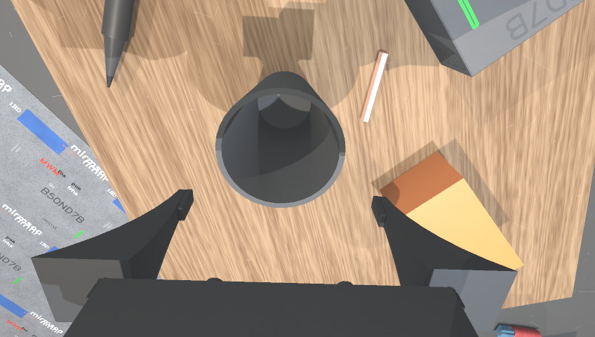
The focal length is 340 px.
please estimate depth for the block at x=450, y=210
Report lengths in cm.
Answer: 25.1 centimetres
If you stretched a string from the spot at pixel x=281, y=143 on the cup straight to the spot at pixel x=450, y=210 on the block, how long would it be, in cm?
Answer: 13.4 centimetres
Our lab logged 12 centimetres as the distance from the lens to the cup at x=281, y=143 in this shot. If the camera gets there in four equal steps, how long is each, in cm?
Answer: 3 centimetres
